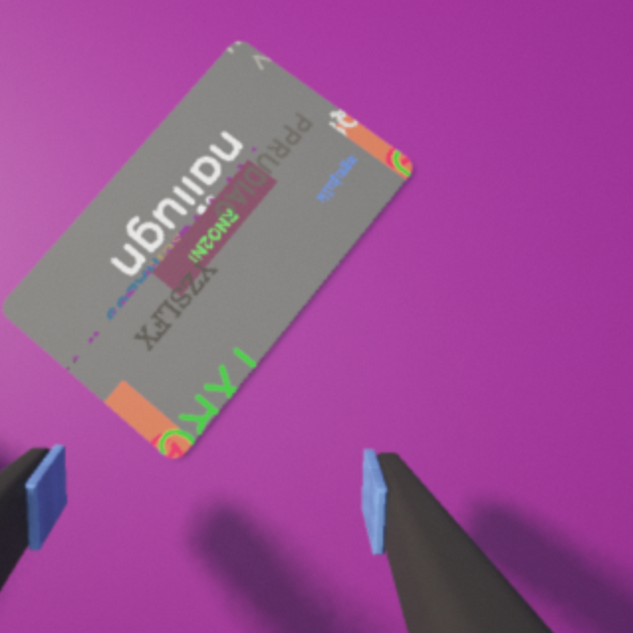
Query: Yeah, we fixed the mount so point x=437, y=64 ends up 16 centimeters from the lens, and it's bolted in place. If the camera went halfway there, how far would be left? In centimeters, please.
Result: 8 centimeters
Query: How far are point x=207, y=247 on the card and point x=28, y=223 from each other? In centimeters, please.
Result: 4.2 centimeters
